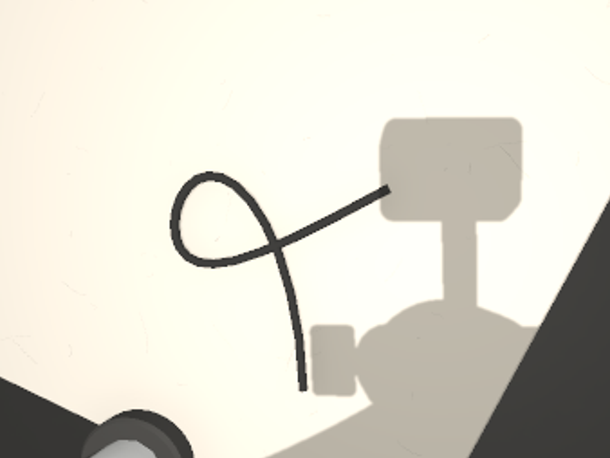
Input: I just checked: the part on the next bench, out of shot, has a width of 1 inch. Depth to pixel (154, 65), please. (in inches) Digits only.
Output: 15.5
